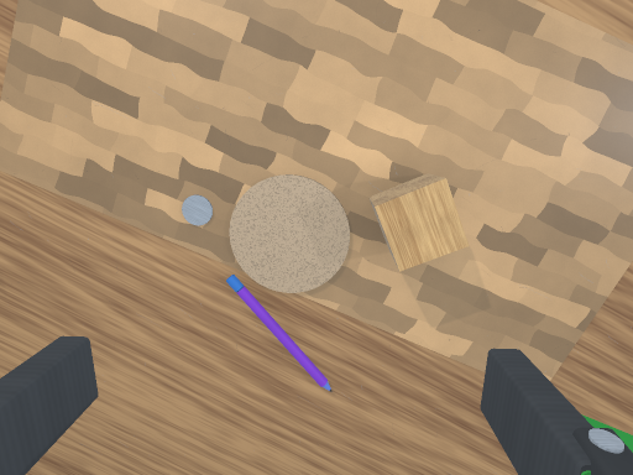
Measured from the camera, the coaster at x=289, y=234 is 28.9 centimeters away.
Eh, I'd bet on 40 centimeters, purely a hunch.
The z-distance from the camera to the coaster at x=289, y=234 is 28.9 centimeters.
